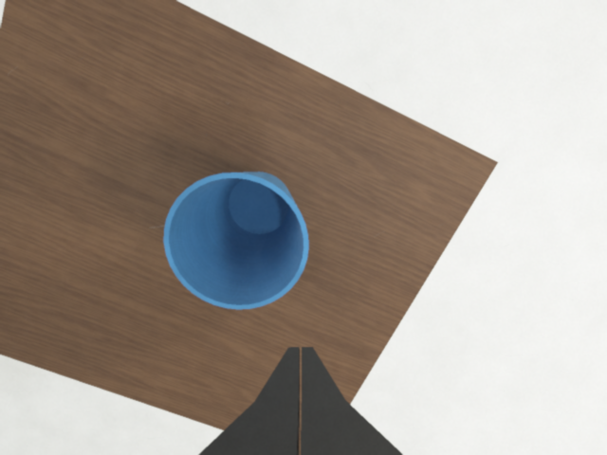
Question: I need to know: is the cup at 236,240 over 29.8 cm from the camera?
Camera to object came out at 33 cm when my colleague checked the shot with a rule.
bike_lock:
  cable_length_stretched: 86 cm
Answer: yep

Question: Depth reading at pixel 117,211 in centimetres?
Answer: approximately 35.5 cm

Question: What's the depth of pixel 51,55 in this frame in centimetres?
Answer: approximately 31.2 cm

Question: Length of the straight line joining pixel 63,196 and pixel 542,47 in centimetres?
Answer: approximately 50.4 cm

